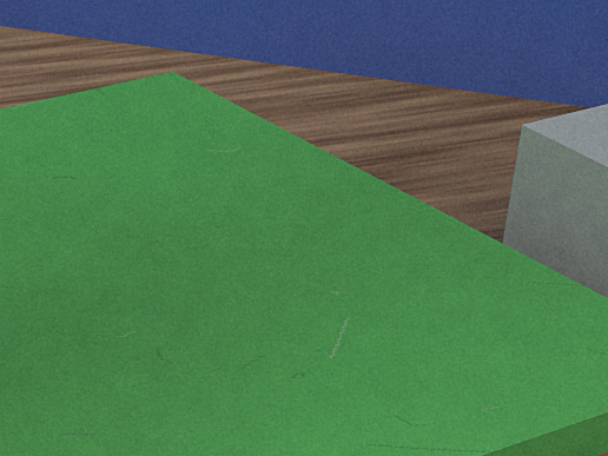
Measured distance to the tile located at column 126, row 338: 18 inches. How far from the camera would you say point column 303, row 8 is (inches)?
About 22.6 inches.
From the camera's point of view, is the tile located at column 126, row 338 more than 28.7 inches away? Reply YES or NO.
NO.
